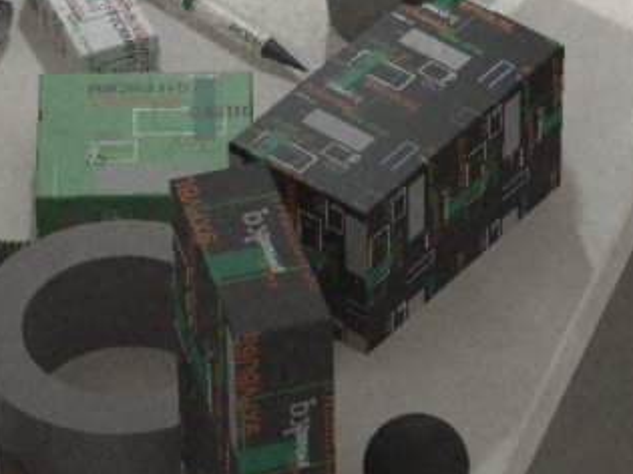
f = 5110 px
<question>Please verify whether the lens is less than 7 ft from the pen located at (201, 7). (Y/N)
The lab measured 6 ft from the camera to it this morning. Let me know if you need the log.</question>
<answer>Y</answer>
